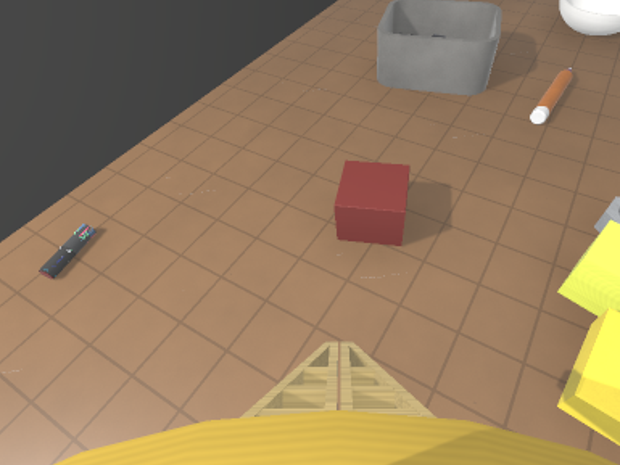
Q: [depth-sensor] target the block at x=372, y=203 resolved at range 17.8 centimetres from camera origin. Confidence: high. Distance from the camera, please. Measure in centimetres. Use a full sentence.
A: Measured from the camera, the block at x=372, y=203 is 17.8 cm away.
